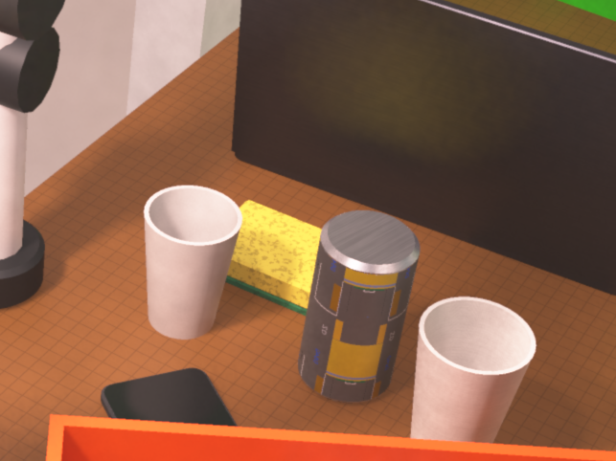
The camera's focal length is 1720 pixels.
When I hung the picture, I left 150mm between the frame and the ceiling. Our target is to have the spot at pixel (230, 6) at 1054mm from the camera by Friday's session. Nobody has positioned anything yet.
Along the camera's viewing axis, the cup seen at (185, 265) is 1159mm out.
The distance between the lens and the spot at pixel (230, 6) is 2213mm.
